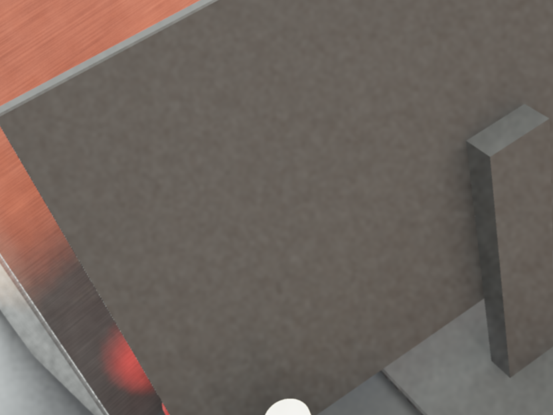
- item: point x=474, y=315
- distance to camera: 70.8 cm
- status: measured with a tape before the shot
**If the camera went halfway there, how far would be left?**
35.4 cm.

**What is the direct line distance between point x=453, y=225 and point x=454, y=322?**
17.1 cm.

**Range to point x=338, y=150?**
47.1 cm.

